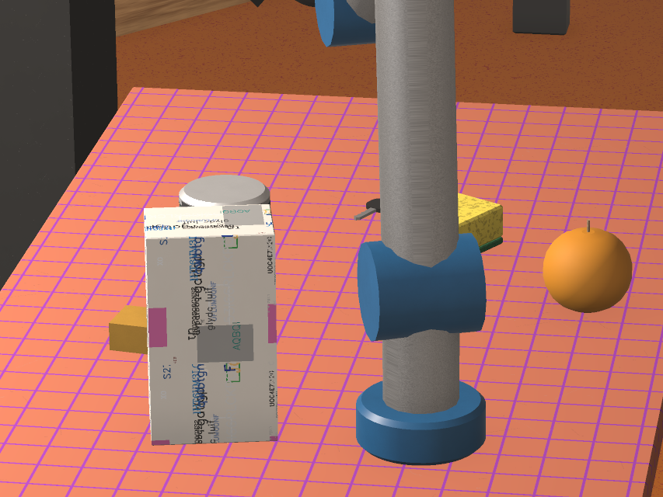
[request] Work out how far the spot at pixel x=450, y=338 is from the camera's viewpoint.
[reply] around 9.3 ft
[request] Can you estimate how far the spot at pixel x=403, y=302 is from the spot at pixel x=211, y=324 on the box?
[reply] around 0.5 ft
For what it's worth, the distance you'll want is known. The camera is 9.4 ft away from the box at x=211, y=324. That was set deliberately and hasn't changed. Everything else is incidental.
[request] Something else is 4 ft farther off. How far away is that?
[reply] 13.4 ft
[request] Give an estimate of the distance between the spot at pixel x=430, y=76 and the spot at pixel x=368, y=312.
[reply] around 0.6 ft
